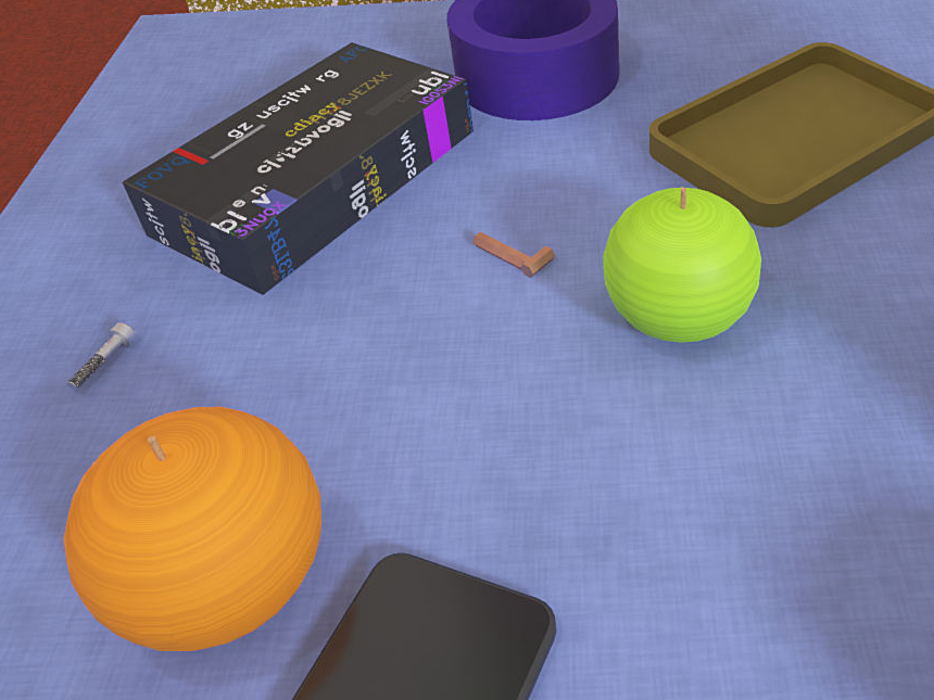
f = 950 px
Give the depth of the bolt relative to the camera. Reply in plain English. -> Its depth is about 448 millimeters.
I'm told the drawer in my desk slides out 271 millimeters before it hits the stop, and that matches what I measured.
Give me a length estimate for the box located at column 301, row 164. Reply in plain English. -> Around 186 millimeters, longest side.
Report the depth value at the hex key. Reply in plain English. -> About 491 millimeters.
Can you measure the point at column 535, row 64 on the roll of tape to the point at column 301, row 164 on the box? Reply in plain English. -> Around 154 millimeters, point to point.
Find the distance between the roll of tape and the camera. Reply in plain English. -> Roughly 573 millimeters.
